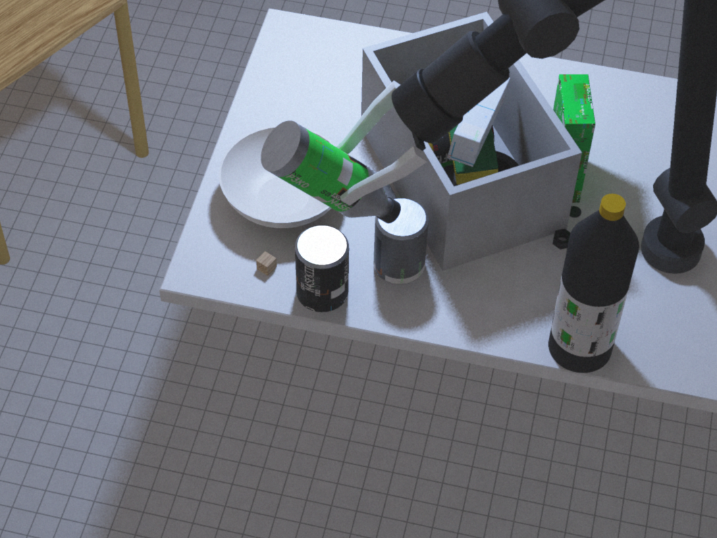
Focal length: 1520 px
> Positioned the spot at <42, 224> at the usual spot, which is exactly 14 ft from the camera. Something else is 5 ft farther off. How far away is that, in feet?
Going by the figure you gave, it's 19 ft.
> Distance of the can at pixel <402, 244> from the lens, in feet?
Depth: 9.5 ft.
